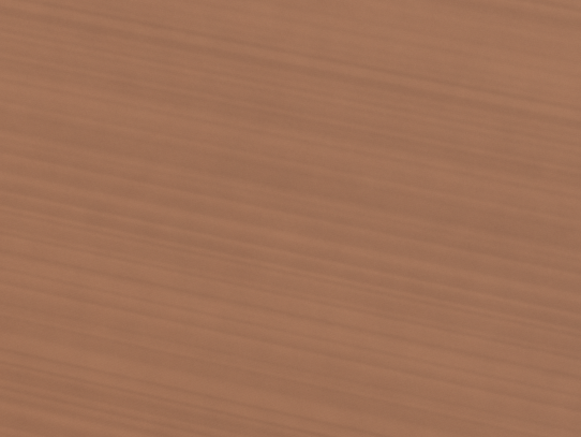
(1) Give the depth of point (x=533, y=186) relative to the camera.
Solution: 360 millimetres
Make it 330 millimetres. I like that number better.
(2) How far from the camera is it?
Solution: 360 millimetres
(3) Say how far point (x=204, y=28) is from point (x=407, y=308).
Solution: 58 millimetres
